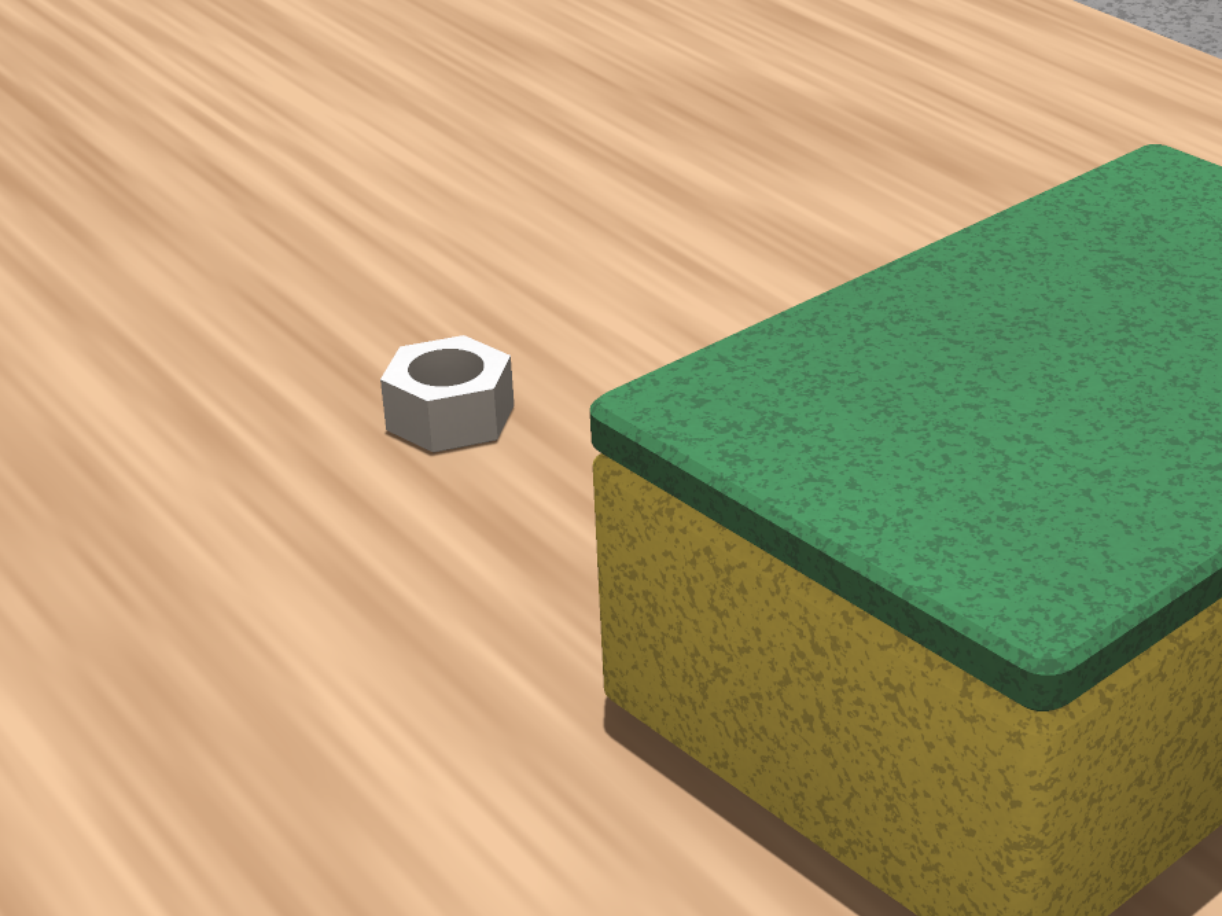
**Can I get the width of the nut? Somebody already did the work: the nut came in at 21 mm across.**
21 mm

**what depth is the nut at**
approximately 340 mm

